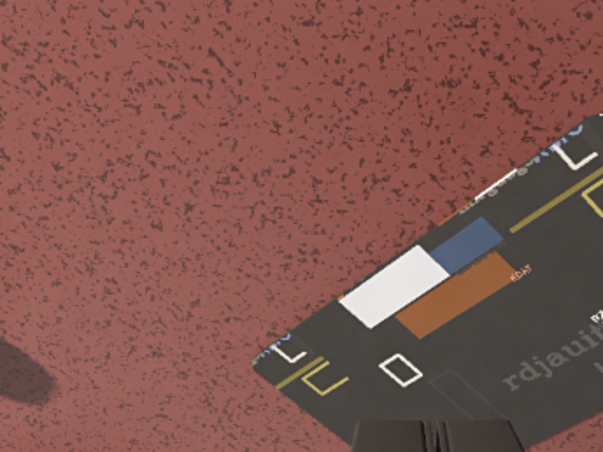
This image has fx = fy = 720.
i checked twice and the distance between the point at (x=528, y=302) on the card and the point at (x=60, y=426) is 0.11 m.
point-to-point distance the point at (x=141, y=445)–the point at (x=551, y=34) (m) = 0.126
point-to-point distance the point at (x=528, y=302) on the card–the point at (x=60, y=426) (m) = 0.11
